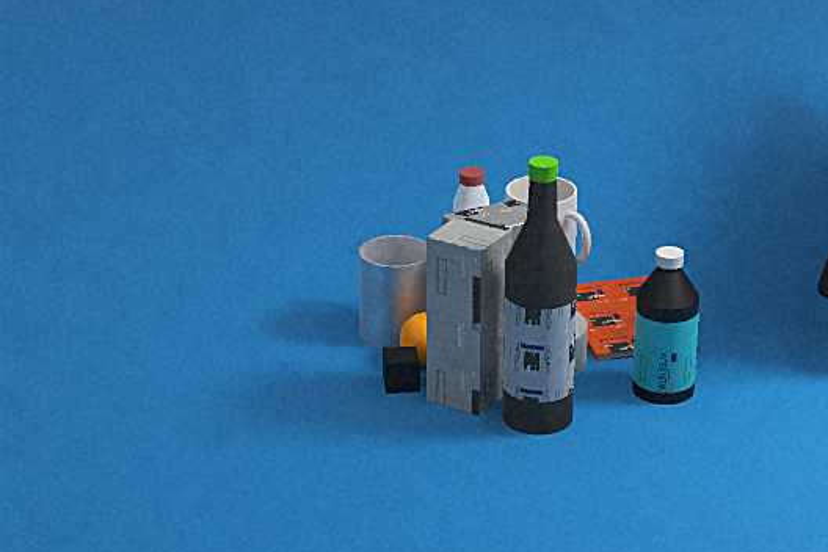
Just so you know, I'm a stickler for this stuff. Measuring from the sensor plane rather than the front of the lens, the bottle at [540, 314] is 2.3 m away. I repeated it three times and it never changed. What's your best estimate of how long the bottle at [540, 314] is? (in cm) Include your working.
Depth ≈ 230.0 cm (as stated)
Opposite edges: (536, 433), (544, 156)
Size in the image = sqrt((544 - 536)^2 + (433 - 156)^2) = 277 px
Focal length ≈ 2240 px
Real size = depth * size in the image / focal length = 230.0 * 277 / 2240 = 28.4 cm
